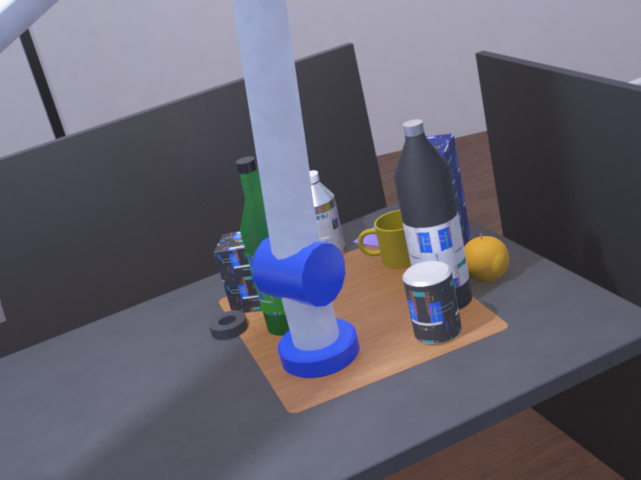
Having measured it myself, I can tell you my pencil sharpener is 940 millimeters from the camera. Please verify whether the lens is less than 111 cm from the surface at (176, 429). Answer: no
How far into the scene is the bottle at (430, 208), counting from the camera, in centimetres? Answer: roughly 142 cm
